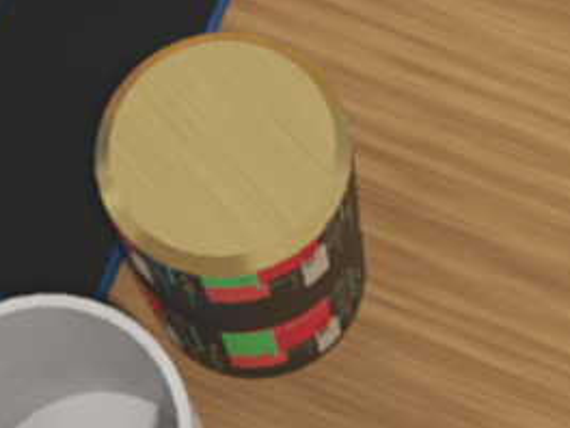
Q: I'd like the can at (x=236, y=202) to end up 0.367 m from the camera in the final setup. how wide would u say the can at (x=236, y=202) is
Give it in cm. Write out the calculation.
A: Depth ≈ 57.4 cm
Opposite edges: (131, 255), (352, 153)
Size in the image = sqrt((352 - 131)^2 + (255 - 153)^2) = 243 px
Focal length ≈ 2250 px
Real size = depth * size in the image / focal length = 57.4 * 243 / 2250 = 6.2 cm
